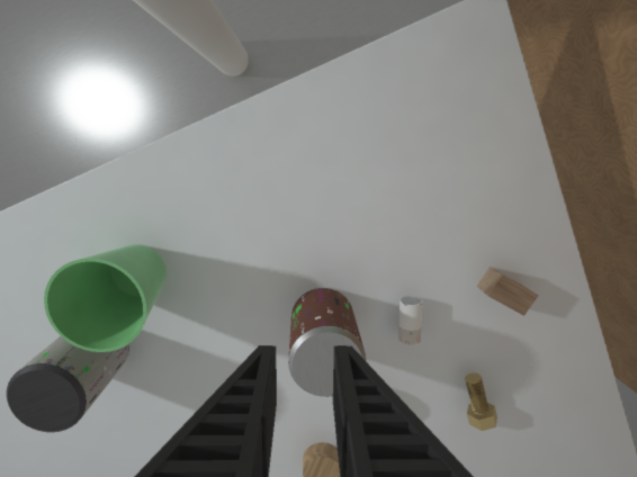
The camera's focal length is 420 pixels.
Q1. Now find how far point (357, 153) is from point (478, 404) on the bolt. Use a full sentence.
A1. The Euclidean distance from point (478, 404) on the bolt to point (357, 153) measures 33.5 cm.

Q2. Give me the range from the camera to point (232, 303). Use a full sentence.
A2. Point (232, 303) sits 49 cm from the camera.

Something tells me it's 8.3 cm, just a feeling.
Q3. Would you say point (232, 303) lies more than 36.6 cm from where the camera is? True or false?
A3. True

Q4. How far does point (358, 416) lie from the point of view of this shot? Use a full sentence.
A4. The depth of point (358, 416) is 7.9 cm.

